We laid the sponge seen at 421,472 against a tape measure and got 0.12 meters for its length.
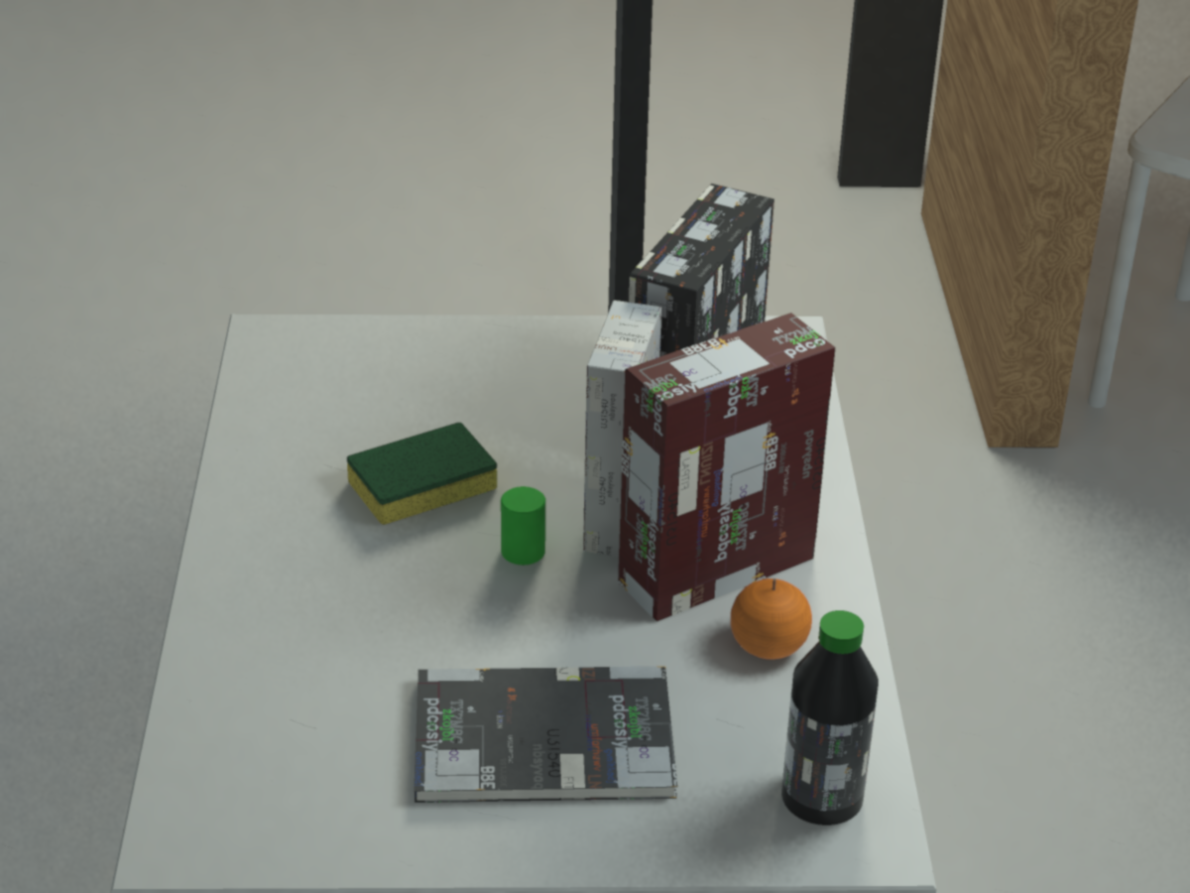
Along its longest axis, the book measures 0.2 meters.
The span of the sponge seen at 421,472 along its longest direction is 0.12 meters.
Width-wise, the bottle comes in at 0.06 meters.
